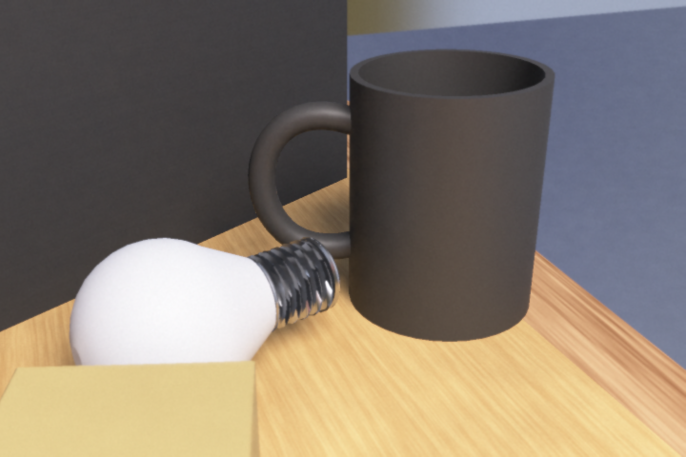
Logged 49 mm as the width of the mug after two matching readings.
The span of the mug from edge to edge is 49 mm.
